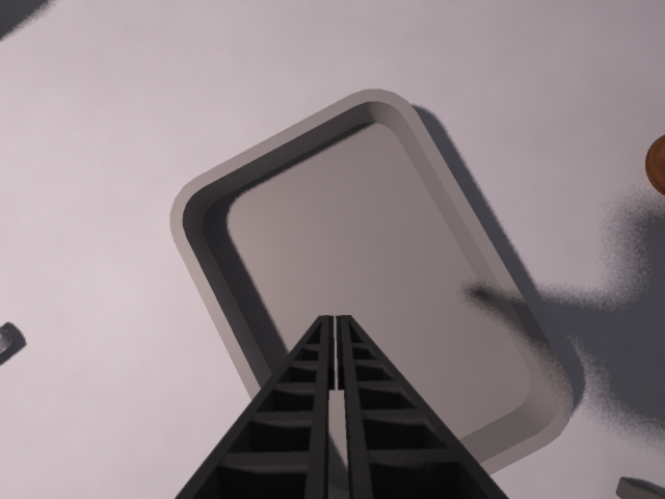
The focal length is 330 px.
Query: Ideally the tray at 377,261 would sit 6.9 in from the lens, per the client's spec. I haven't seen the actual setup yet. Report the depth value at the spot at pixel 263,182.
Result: 8.9 in.
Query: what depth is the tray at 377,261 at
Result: 8.7 in.
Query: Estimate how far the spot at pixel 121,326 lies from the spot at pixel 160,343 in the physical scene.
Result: 1.2 in.
